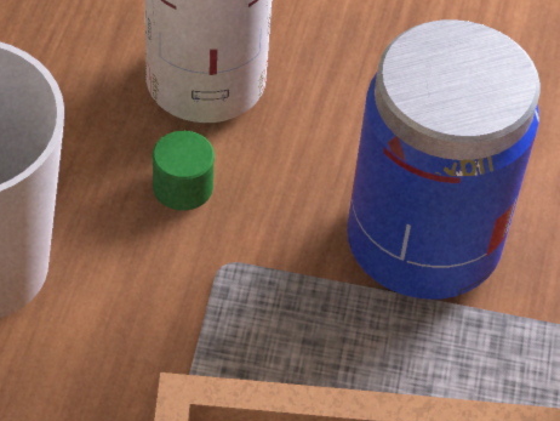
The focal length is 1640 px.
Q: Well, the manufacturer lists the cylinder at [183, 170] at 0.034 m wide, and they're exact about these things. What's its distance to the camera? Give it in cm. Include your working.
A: True size ≈ 3.4 cm (given)
Opposite edges: (153, 171), (212, 171)
Size in pixels = 212 - 153 = 59 px
Depth = focal length · true size / size in pixels = 1640 · 3.4 / 59 = 94.5 cm
